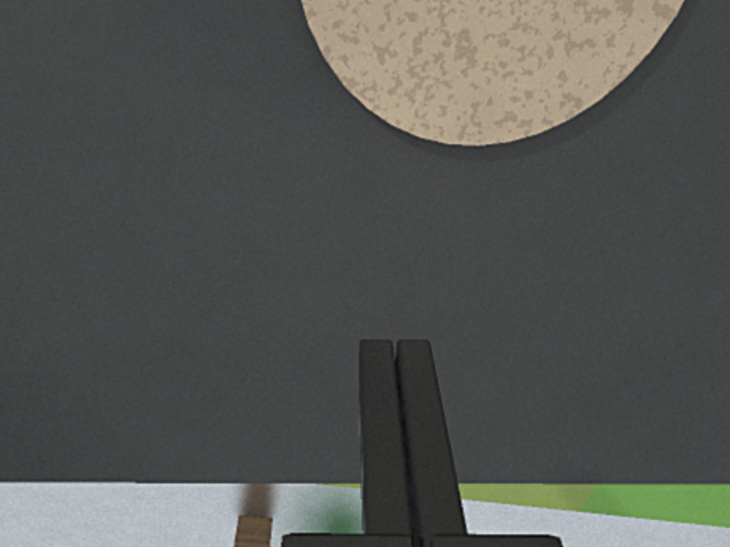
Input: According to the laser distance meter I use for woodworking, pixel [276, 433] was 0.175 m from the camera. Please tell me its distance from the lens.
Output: The depth is 0.175 m.
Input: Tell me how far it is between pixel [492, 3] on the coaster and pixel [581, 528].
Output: It comes to 1.642 m.
